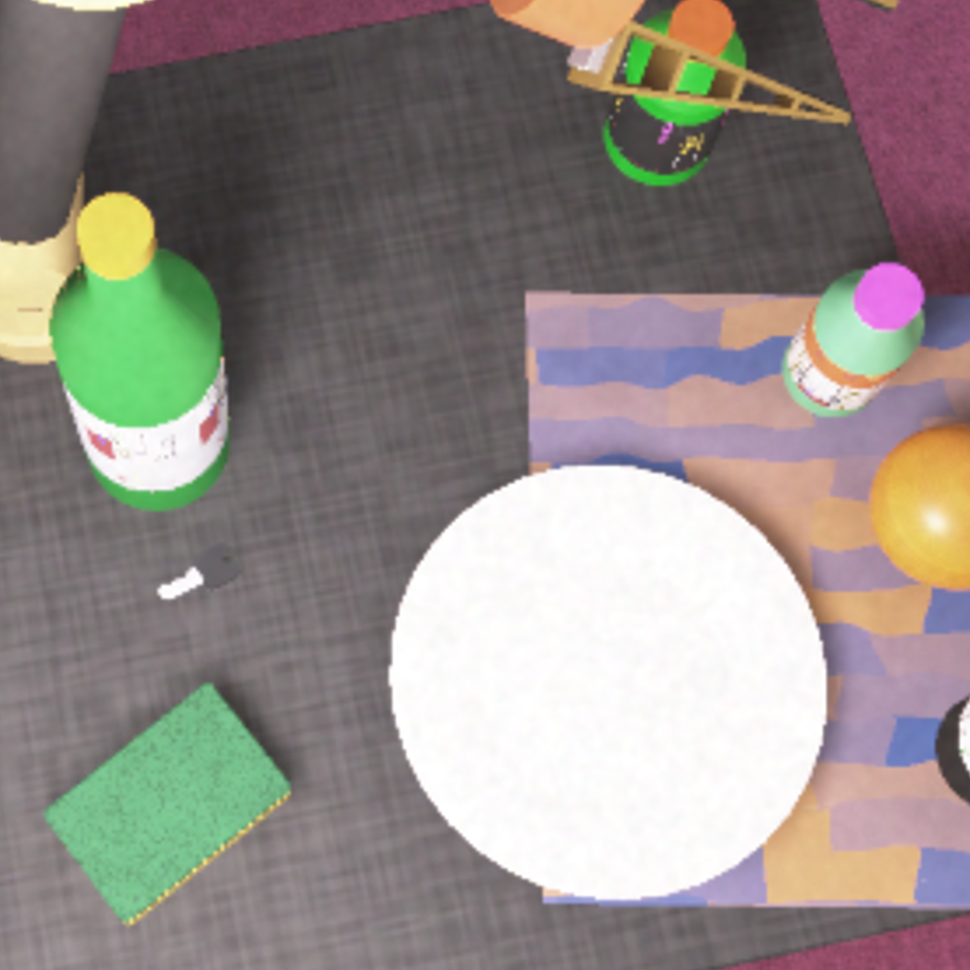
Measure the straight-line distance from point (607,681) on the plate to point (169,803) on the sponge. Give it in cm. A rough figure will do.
23 cm.

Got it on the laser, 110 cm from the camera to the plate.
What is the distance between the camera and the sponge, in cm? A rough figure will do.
106 cm.

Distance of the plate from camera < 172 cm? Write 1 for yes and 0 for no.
1

